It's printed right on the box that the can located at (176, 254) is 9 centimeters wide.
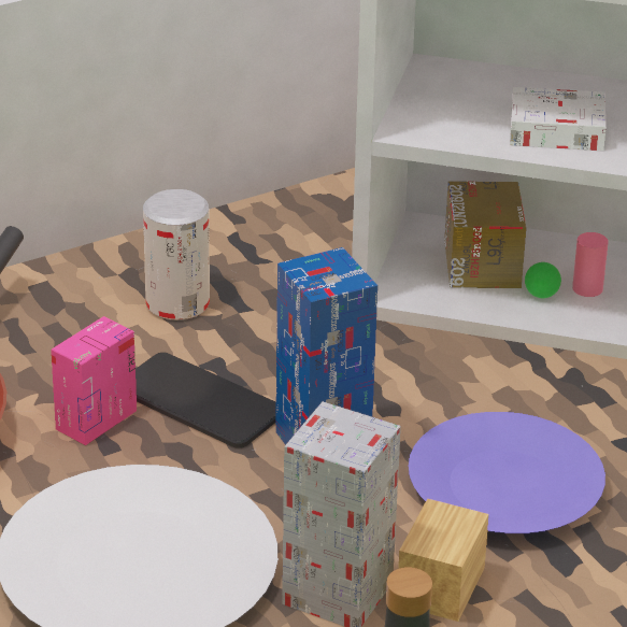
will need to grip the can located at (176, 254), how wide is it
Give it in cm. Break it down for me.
Real span = 9.0 cm (as stated)
So the width is 9.0 cm.
